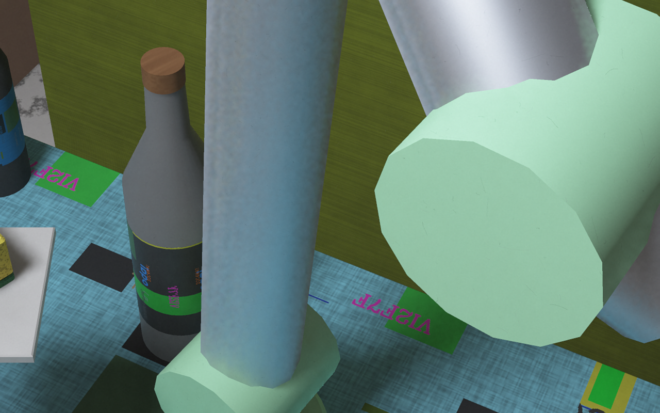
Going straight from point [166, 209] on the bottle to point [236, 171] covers 21.9 centimeters.
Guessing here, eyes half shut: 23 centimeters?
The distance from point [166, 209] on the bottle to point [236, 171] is 21.9 centimeters.
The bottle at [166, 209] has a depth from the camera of 86.9 centimeters.
